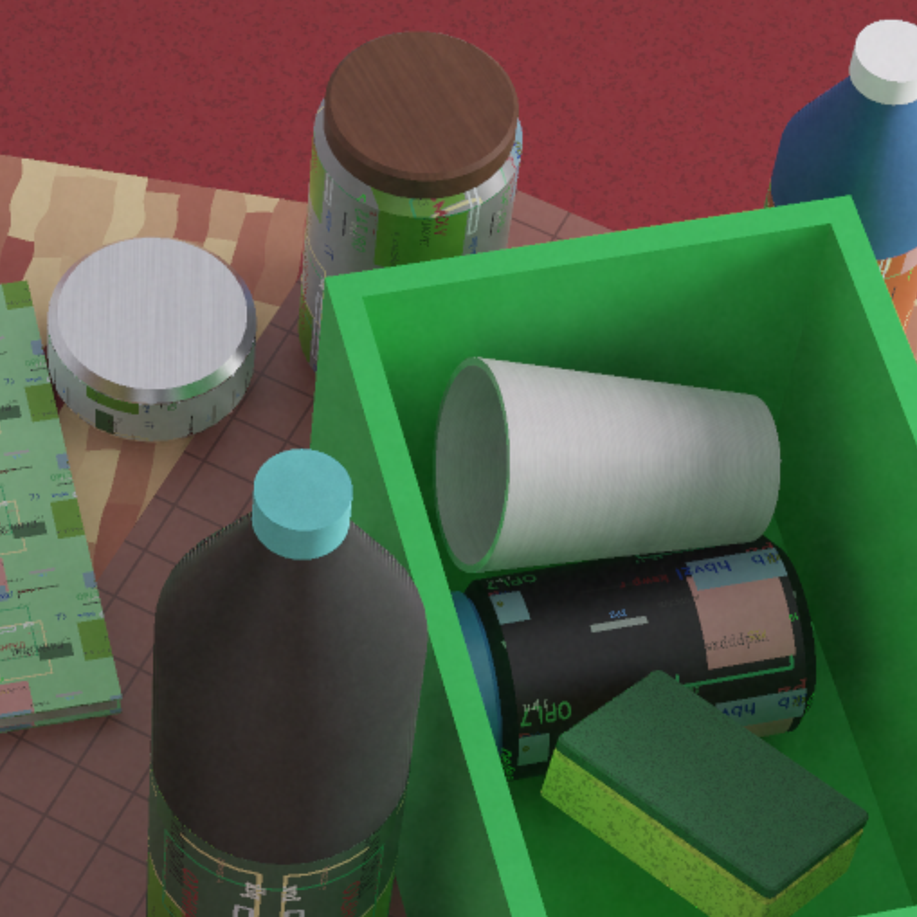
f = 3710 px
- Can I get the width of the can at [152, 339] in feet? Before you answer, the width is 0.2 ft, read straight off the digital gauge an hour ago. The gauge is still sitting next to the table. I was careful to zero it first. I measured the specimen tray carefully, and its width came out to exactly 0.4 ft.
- 0.2 ft
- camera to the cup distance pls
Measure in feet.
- 3.2 ft
